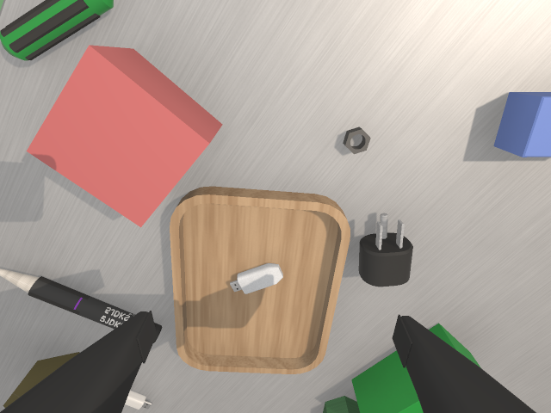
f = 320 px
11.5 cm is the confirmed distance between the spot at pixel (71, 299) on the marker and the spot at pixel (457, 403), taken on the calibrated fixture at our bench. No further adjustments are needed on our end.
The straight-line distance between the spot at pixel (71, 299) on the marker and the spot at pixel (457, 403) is 11.5 cm.
